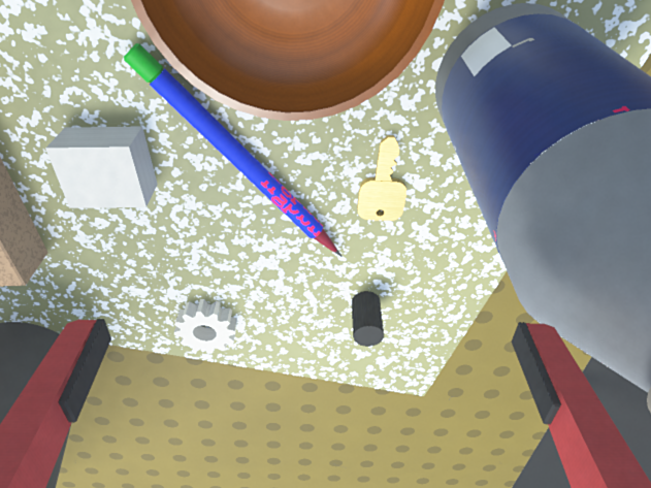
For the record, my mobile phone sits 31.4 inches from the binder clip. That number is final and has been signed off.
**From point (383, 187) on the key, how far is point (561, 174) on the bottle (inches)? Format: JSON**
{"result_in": 4.7}

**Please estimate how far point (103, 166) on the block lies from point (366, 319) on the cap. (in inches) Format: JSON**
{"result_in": 5.5}

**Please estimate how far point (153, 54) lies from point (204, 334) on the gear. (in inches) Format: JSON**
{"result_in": 6.1}

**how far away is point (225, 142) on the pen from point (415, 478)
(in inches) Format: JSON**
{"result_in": 12.5}

